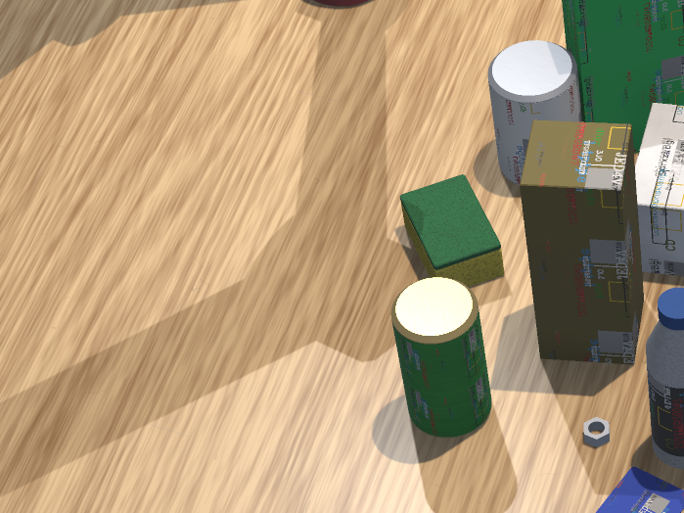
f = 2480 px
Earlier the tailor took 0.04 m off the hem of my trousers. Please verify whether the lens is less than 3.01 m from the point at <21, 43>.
Yes.
